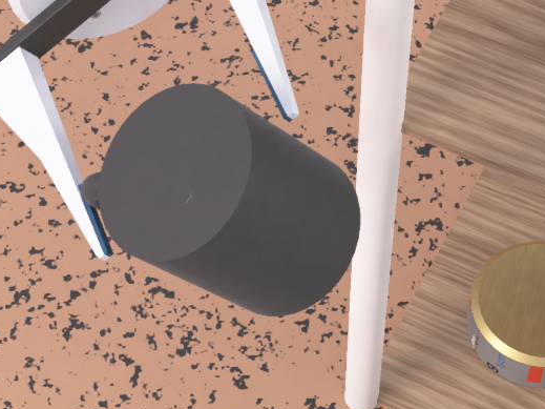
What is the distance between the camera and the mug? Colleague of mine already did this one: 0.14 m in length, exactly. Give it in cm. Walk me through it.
Real size ≈ 14.0 cm (from the question)
Edge pixels: (115, 134), (340, 278)
Apparent size = √((340 − 115)² + (278 − 134)²) = 267 px
Focal length ≈ 1700 px
Distance = focal length × real size ÷ apparent size = 1700 × 14.0 ÷ 267 = 89.1 cm
